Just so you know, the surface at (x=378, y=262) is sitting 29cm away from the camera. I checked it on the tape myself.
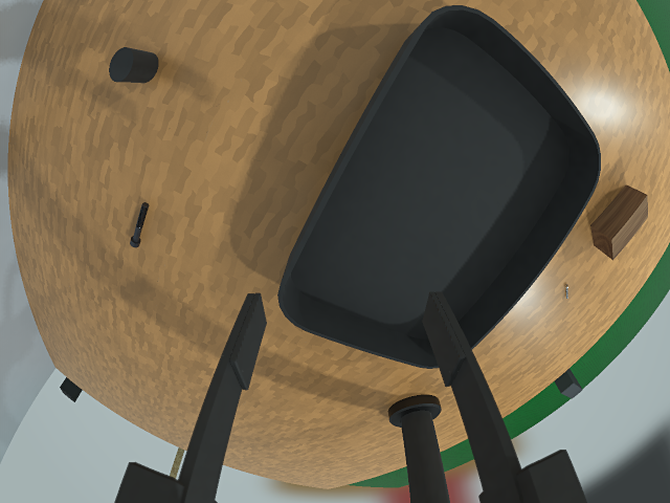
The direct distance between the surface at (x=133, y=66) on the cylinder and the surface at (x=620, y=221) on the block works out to 62cm.
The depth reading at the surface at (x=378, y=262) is 29cm.
